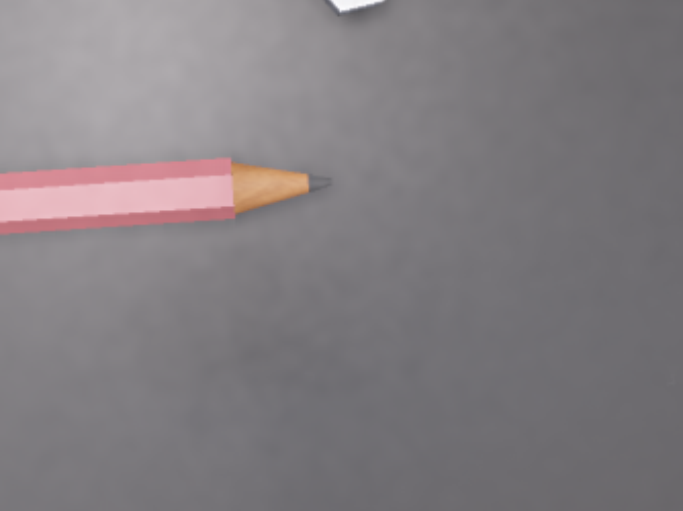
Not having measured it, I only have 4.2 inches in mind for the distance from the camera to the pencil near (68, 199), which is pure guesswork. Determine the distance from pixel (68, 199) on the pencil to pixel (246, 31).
1.7 inches.
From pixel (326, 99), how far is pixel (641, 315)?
2.9 inches.
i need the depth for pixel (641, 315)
6.4 inches.
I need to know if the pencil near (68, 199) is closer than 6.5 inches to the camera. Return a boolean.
True
